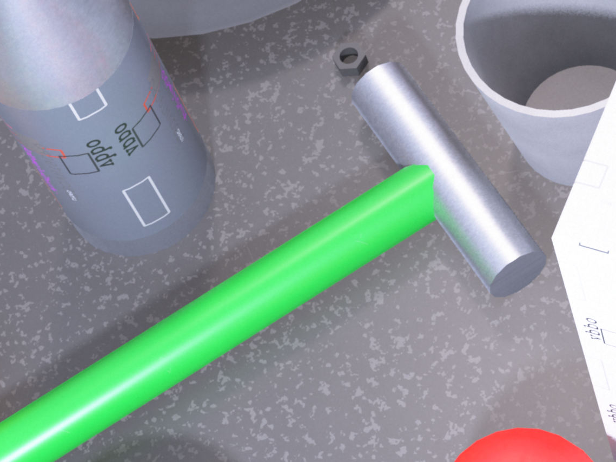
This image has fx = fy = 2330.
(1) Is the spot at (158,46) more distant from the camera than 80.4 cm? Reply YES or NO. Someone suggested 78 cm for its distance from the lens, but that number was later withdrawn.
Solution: YES
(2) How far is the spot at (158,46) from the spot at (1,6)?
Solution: I get 19.8 cm.
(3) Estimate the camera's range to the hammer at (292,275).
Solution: The depth is 94.1 cm.
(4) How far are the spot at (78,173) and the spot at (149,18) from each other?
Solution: It comes to 12.1 cm.
